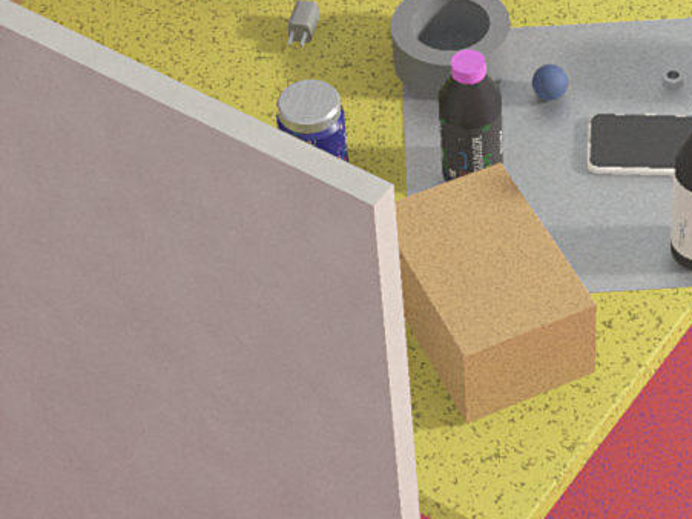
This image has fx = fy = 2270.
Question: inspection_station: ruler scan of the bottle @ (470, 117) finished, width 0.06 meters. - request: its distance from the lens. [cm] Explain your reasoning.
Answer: Actual span ≈ 6.0 cm (given)
Opposite edges: (439, 116), (500, 113)
Apparent span = √((500 - 439)² + (116 - 113)²) = 61 px
Depth = focal length × actual span / apparent span = 2270 × 6.0 / 61 = 223.3 cm
